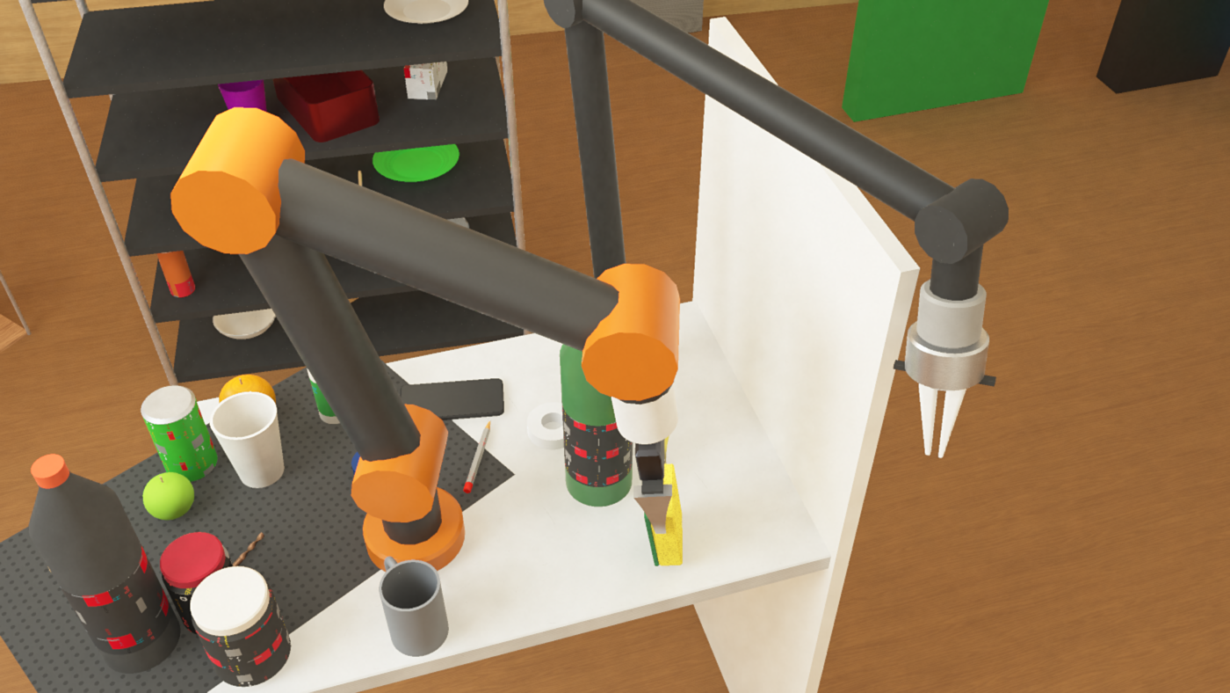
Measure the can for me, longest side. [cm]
13.1 centimeters
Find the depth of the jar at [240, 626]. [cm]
118.5 centimeters
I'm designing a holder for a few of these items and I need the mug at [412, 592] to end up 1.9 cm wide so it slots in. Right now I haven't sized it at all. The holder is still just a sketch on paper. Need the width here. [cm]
6.4 centimeters
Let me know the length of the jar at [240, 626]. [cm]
13.6 centimeters
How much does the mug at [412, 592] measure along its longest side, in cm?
10.9 centimeters
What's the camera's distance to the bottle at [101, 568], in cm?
114.7 centimeters
